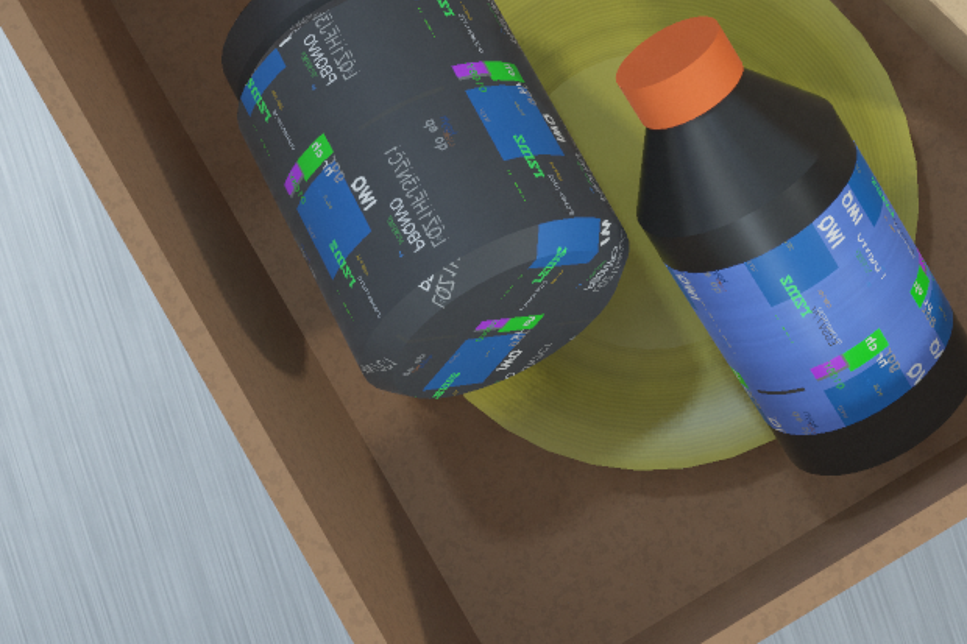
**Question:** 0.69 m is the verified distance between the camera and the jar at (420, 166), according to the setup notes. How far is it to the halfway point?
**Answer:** 0.345 m.

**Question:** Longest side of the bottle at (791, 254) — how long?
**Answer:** About 0.128 m.

